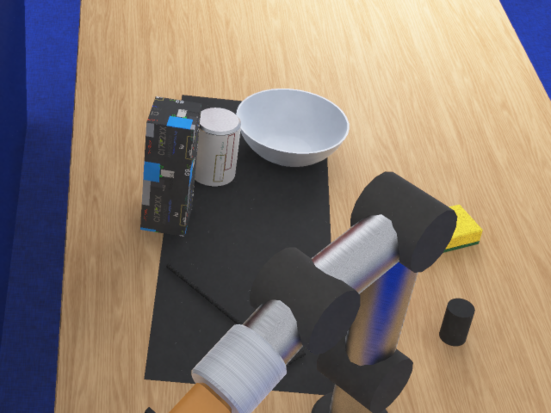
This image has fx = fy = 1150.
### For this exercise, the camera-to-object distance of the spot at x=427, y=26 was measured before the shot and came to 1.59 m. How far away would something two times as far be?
3.18 m

